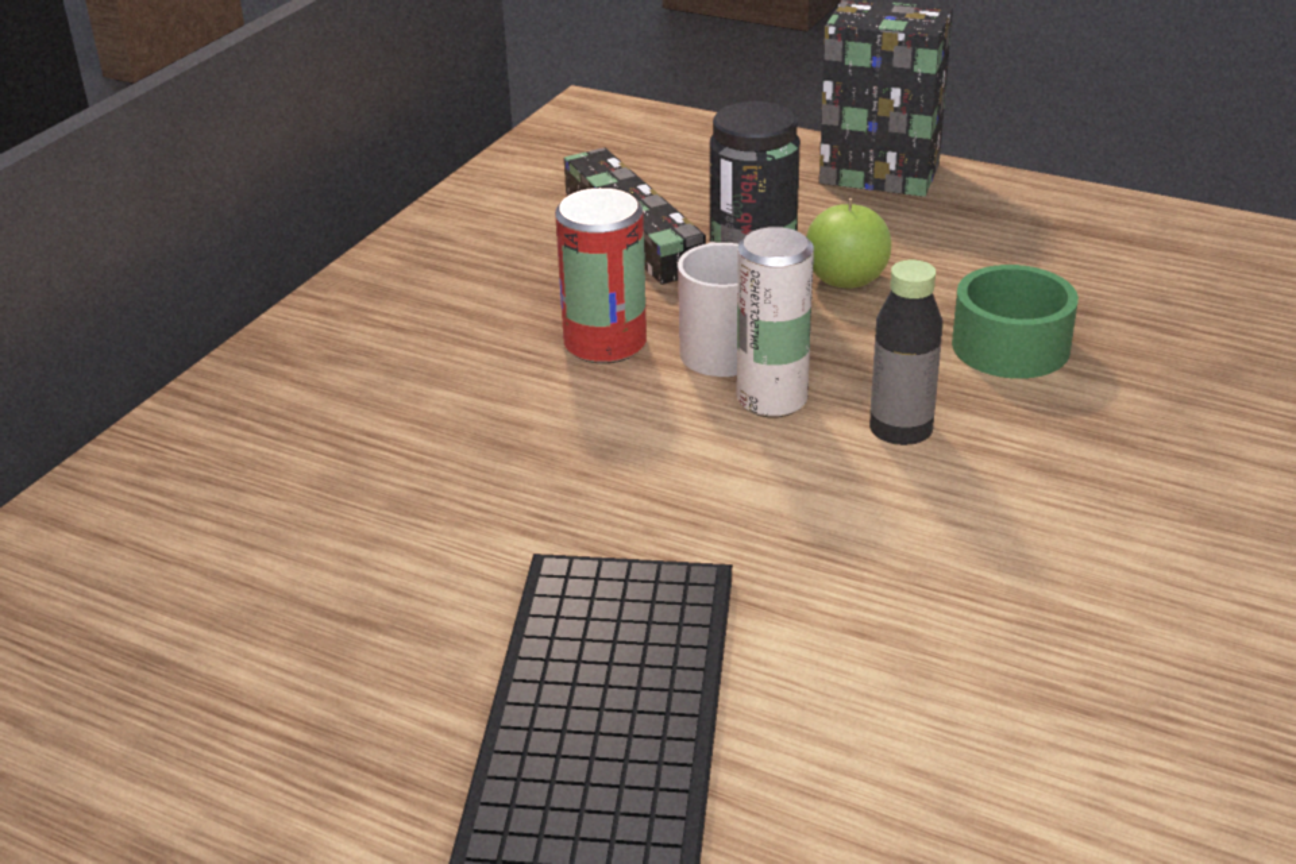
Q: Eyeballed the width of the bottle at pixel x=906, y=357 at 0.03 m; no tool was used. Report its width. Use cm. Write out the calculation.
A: Depth ≈ 111.7 cm
Edge pixels: (875, 350), (938, 355)
Span in the image = √((938 − 875)² + (355 − 350)²) = 63 px
Focal length ≈ 1610 px
Actual span = depth × span in the image / focal length = 111.7 × 63 / 1610 = 4.4 cm
